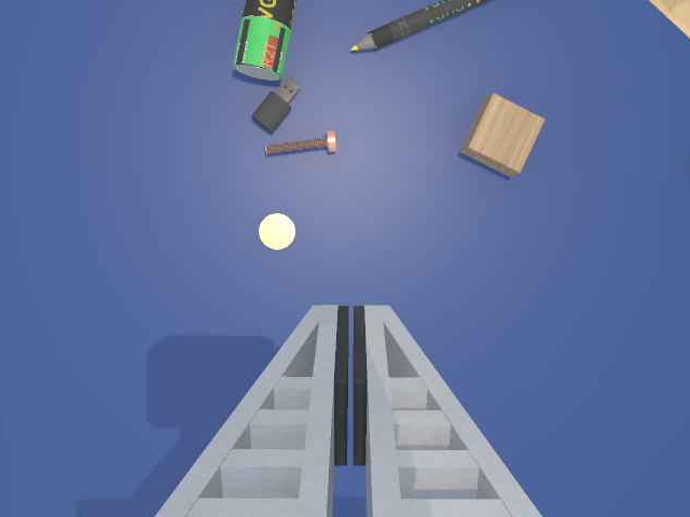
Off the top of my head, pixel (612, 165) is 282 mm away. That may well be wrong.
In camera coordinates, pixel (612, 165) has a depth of 363 mm.
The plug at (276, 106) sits 336 mm from the camera.
